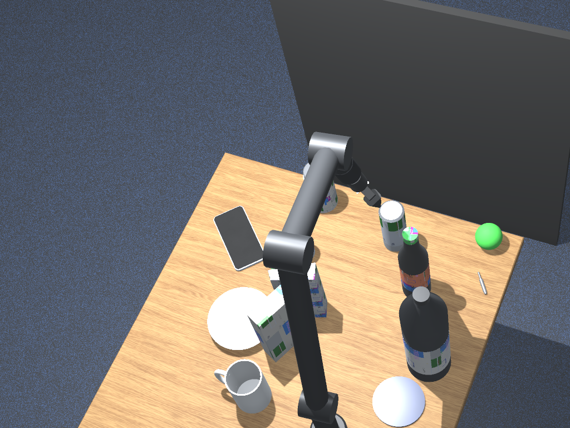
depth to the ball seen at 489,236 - 6.7ft
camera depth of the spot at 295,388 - 6.5ft
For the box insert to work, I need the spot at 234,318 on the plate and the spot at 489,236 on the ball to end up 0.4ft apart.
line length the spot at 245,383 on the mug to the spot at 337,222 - 1.4ft
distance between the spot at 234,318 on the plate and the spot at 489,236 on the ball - 1.8ft
